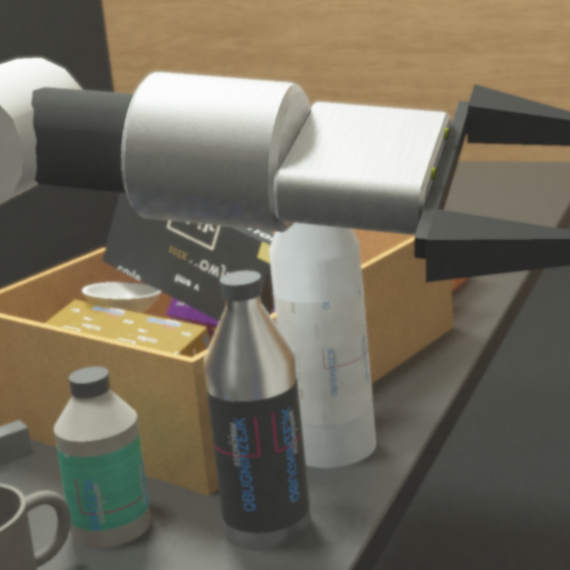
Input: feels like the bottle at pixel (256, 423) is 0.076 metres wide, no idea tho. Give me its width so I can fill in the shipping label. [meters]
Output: About 0.066 metres.
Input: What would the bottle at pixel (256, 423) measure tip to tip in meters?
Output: About 0.213 metres.
